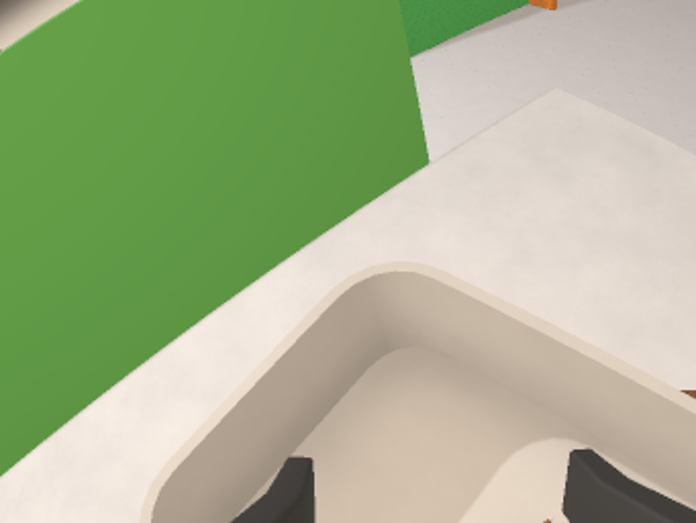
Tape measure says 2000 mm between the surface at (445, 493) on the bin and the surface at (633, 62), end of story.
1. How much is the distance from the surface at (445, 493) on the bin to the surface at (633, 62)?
2000 mm
